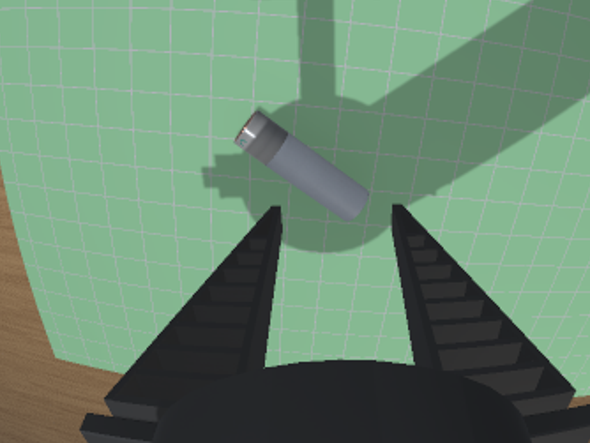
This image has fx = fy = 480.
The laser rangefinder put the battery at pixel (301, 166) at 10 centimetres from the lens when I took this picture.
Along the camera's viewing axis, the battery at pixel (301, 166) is 10 centimetres out.
